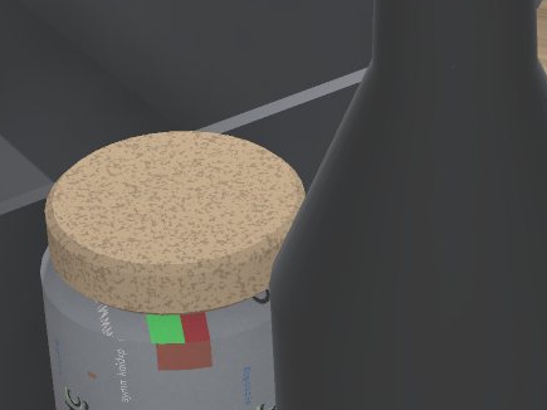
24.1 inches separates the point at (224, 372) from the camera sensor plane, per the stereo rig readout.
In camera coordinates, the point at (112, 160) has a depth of 25.1 inches.
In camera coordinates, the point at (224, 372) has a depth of 24.1 inches.
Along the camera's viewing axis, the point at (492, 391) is 18.8 inches out.
